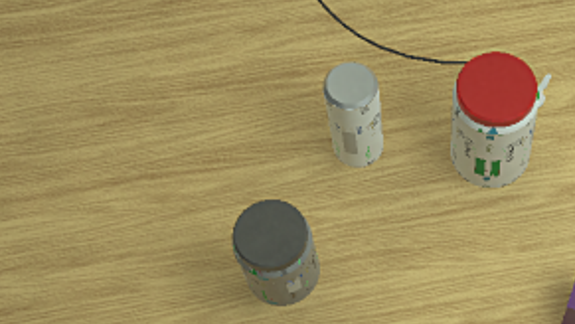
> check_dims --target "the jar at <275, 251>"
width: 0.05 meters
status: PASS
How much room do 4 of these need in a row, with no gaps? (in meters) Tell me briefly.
It works out to 0.2 meters.
